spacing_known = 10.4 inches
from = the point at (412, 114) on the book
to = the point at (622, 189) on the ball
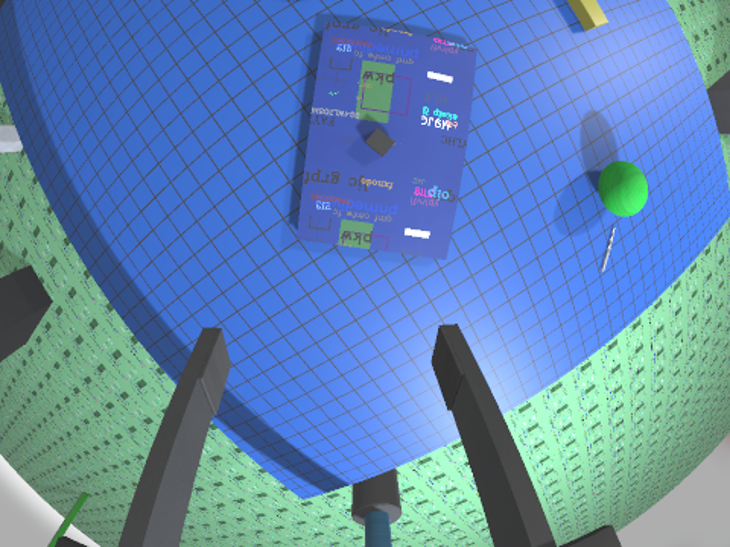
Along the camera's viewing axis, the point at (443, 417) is 17.9 inches out.
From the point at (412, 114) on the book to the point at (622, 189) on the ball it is 10.4 inches.
